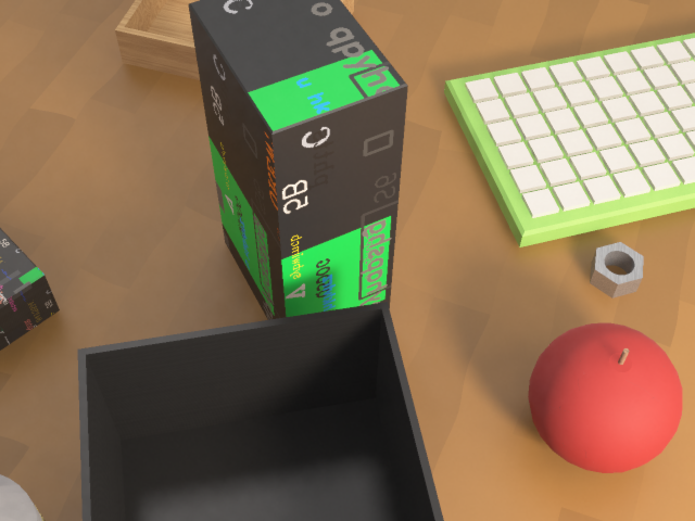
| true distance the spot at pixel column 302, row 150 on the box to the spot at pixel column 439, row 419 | 17.2 cm |
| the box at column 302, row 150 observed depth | 37.9 cm |
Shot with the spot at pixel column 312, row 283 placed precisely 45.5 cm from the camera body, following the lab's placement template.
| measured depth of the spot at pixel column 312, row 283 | 45.5 cm |
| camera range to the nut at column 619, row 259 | 53.2 cm |
